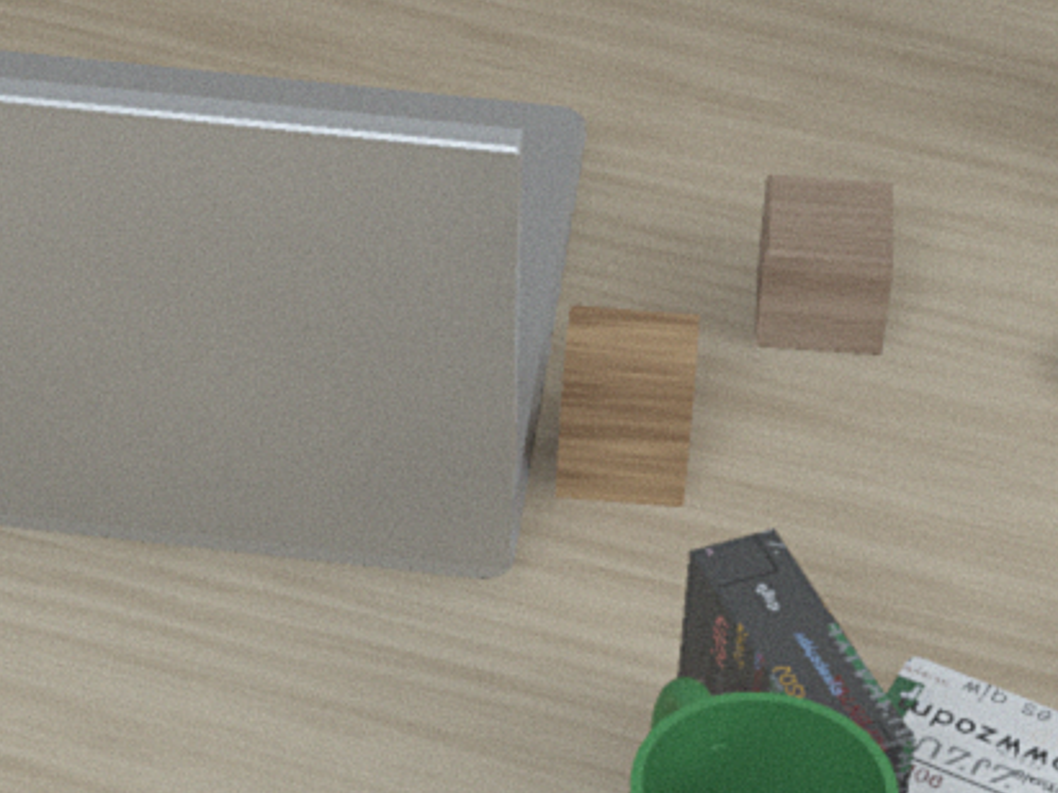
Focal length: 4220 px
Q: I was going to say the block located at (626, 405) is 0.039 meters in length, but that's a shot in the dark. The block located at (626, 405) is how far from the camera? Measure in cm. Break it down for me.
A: True span ~ 5.9 cm
Opposite edges: (619, 500), (634, 310)
Apparent span = sqrt((634 - 619)**2 + (500 - 310)**2) = 191 px
Depth = focal length * true span / apparent span = 4220 * 5.9 / 191 = 130.4 cm
